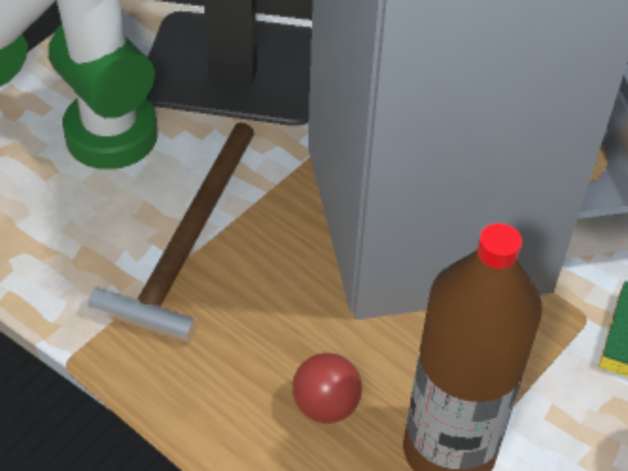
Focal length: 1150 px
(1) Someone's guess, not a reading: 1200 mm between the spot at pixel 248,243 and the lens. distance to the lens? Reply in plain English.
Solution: That's 1242 mm.
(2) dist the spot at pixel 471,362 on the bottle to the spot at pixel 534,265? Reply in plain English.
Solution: I get 290 mm.
